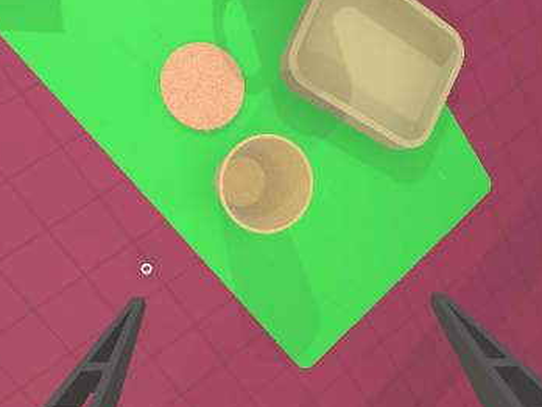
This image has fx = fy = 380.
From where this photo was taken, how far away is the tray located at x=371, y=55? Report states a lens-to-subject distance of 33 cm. 33 cm
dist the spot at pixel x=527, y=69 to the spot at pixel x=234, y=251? 33.1 cm
